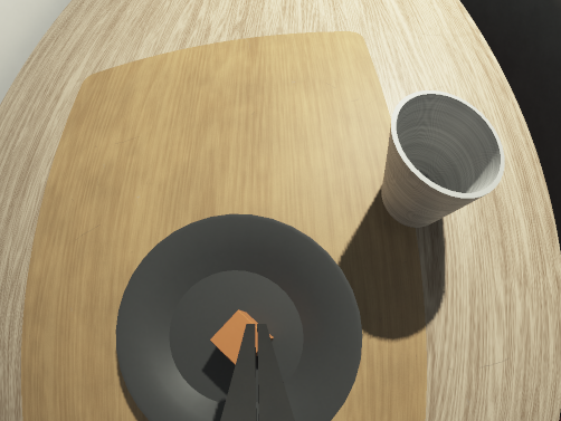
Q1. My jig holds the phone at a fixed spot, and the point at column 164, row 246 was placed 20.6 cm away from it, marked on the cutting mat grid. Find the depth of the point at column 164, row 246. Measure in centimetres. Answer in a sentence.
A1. The distance from the camera to the point at column 164, row 246 is 20.6 cm.

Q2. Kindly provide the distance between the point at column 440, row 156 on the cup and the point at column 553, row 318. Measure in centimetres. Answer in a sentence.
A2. Between the point at column 440, row 156 on the cup and the point at column 553, row 318, the distance is 17.2 cm.

